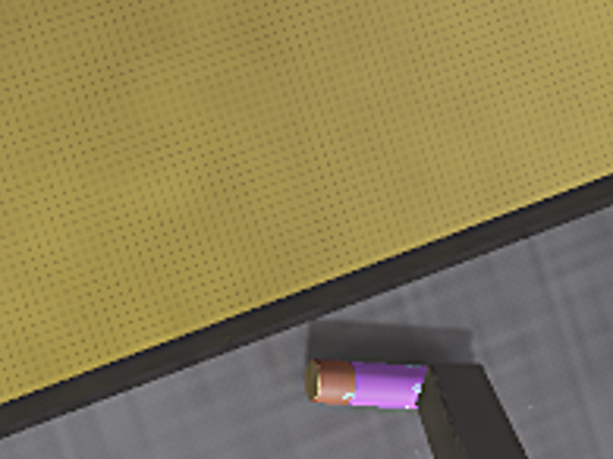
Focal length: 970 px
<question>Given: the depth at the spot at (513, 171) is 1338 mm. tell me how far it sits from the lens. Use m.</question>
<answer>1.338m.</answer>
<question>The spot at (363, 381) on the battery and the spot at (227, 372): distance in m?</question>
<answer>0.032m.</answer>
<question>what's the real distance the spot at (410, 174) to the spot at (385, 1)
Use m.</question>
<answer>0.219m.</answer>
